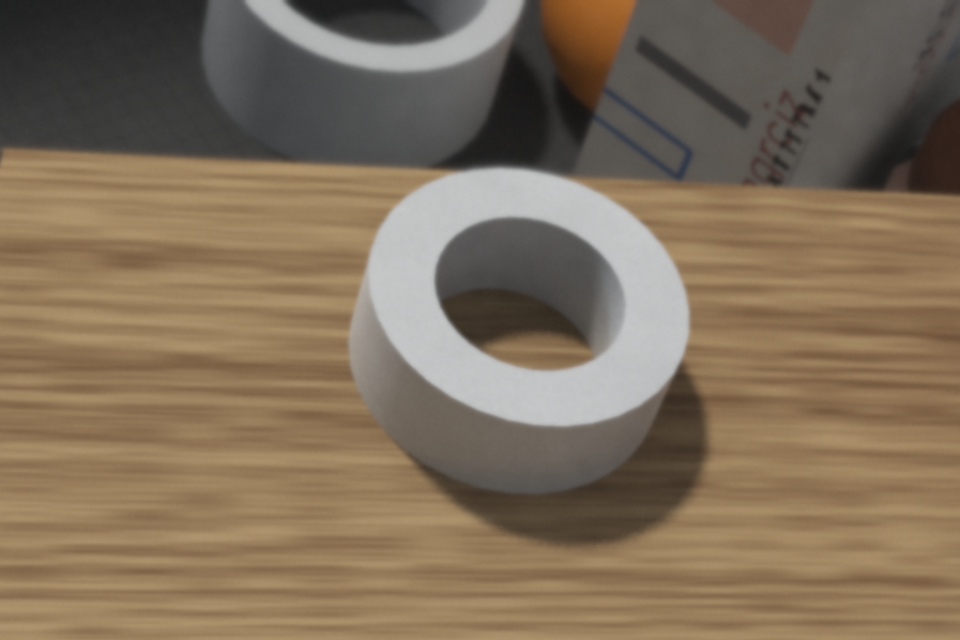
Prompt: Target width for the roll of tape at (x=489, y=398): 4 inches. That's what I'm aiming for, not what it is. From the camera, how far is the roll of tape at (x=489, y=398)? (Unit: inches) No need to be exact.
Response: 15 inches

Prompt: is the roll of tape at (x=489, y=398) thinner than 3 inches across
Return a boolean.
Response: true

